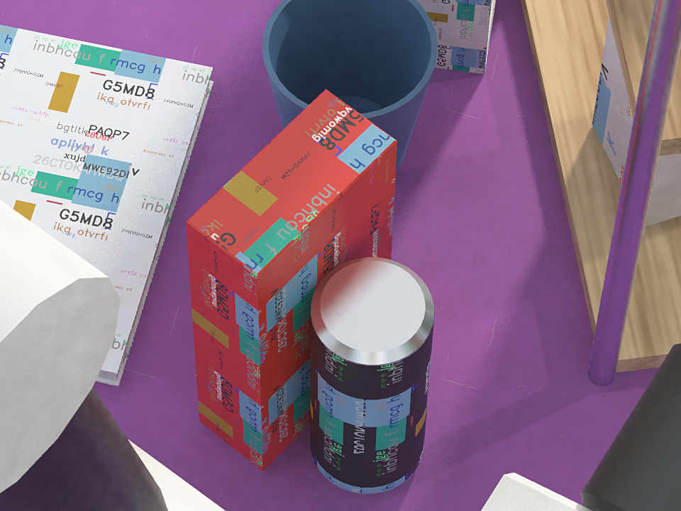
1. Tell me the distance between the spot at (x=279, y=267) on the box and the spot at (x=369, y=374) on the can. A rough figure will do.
7 cm
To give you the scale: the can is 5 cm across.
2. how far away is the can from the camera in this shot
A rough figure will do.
118 cm
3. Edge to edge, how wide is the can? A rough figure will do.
5 cm
